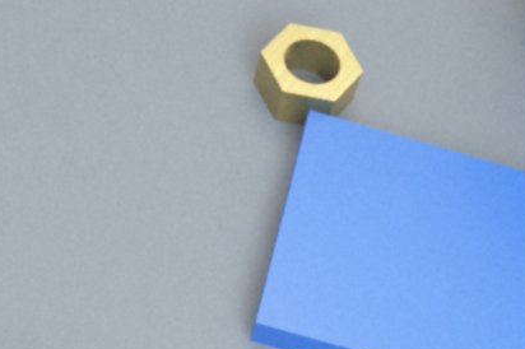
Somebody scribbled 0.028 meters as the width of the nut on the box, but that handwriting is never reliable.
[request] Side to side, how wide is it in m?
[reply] About 0.029 meters.
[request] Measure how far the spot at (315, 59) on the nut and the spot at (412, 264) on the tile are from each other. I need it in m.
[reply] About 0.076 meters.
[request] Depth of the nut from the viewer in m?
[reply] About 0.631 meters.
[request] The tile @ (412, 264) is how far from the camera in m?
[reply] About 0.593 meters.
